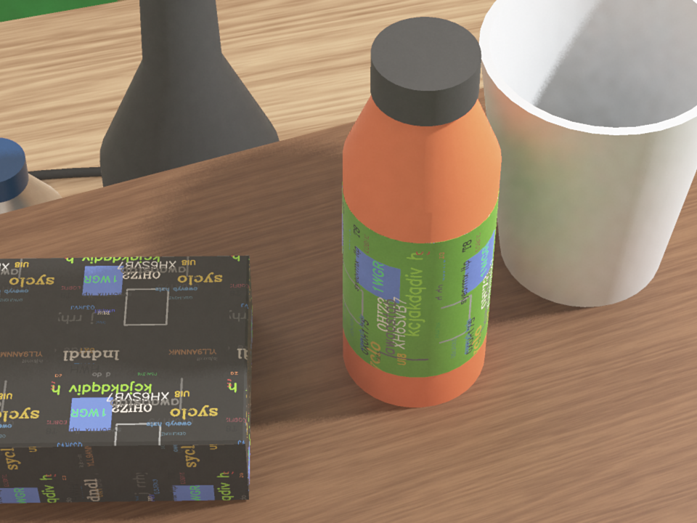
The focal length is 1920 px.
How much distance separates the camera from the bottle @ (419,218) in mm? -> ~534 mm.
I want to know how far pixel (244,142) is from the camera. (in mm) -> ~780 mm.
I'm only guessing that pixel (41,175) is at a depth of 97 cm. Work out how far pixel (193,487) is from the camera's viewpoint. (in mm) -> ~568 mm.
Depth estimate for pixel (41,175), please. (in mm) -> ~1052 mm.
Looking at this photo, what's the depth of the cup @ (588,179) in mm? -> ~570 mm.
